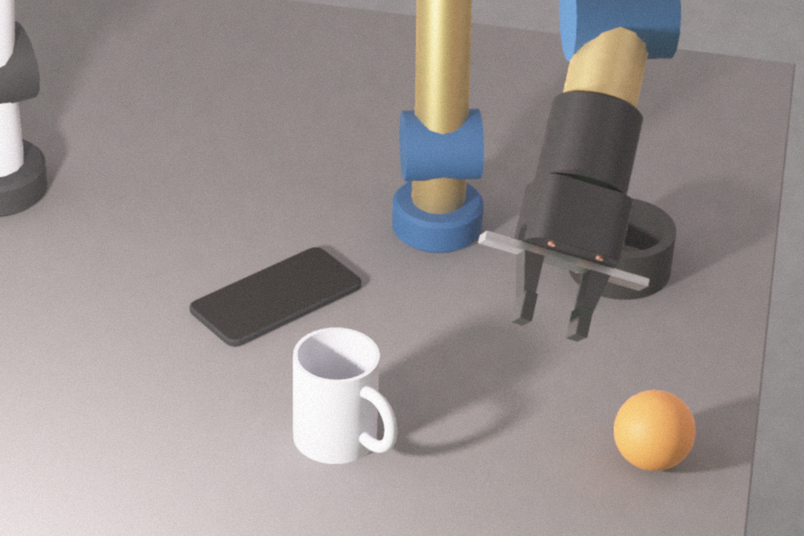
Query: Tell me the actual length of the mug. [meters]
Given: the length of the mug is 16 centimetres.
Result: 0.16 metres
